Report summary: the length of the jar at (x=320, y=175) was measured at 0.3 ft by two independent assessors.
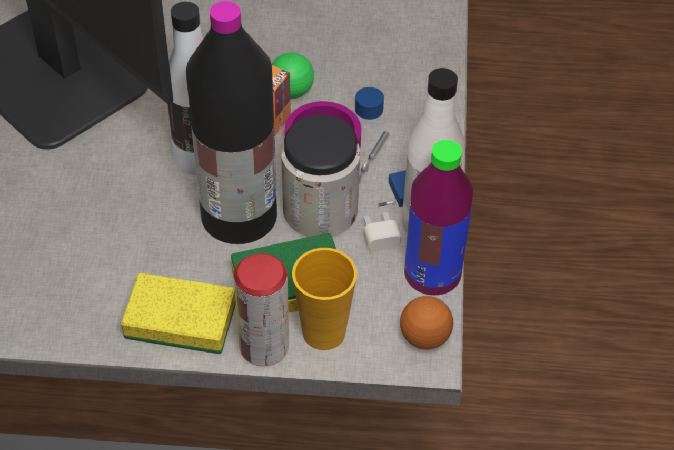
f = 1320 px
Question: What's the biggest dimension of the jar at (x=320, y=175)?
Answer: Based on your figure, 0.3 ft.

